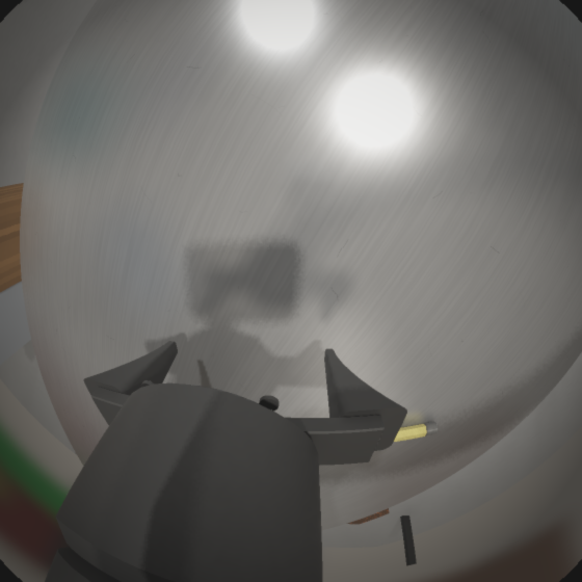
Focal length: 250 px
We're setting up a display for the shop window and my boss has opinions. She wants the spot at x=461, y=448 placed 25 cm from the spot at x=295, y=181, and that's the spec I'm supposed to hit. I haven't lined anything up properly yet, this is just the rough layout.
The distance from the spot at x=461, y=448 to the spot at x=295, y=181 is 28 cm.
